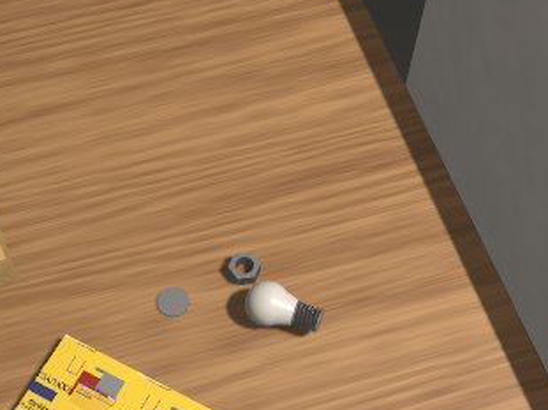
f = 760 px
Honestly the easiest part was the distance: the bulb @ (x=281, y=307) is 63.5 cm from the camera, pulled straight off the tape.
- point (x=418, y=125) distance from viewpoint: 77.7 cm.
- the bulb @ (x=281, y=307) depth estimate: 63.5 cm.
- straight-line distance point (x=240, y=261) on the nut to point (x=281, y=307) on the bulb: 7.2 cm.
